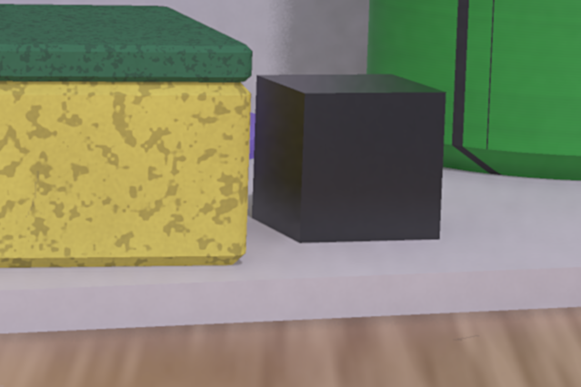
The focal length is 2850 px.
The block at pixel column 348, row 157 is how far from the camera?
Roughly 495 mm.

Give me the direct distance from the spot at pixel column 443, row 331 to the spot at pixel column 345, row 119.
About 52 mm.

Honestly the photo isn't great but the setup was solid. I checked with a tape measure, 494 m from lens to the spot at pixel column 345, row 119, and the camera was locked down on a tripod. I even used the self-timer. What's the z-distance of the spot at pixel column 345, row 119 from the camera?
About 494 mm, going by the photo. Is 494 m a typo?

